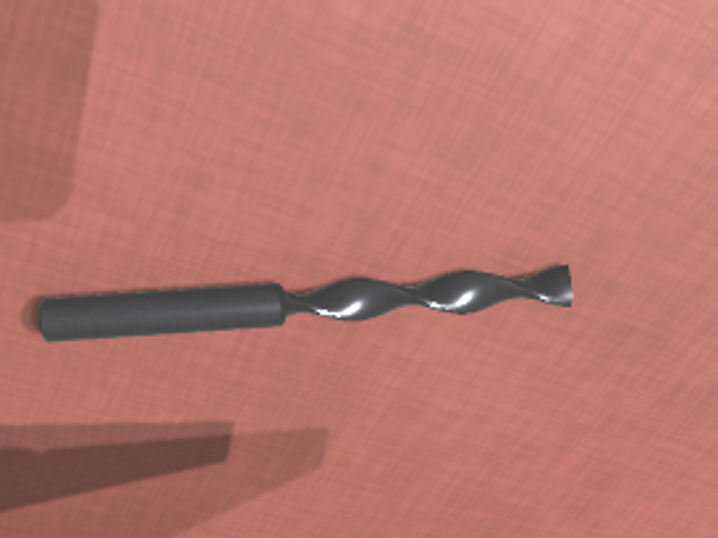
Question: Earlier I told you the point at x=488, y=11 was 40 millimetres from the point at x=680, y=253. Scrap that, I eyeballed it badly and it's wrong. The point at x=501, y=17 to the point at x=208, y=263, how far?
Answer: 62 millimetres

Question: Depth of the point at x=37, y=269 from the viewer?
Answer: 142 millimetres

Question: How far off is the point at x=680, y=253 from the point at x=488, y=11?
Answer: 59 millimetres

